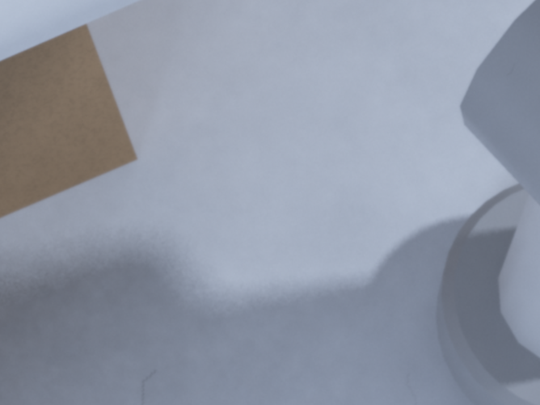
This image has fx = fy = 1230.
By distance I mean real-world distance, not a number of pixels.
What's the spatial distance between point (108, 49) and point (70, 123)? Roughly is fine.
7 centimeters

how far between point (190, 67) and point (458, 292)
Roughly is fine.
15 centimeters

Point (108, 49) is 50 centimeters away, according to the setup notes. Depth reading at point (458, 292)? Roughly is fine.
42 centimeters

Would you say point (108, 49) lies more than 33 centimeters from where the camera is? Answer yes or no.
yes

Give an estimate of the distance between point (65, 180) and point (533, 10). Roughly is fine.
24 centimeters

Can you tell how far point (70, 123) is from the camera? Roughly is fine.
43 centimeters

